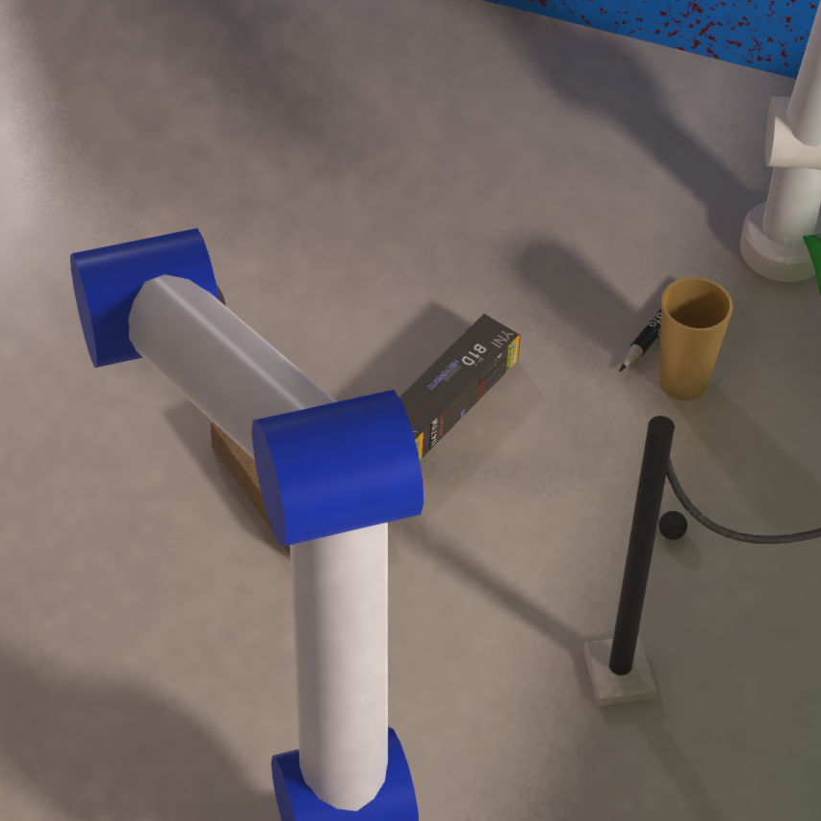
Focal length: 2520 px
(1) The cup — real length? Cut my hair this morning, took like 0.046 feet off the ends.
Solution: 0.4 feet
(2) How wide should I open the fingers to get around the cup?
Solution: 0.2 feet
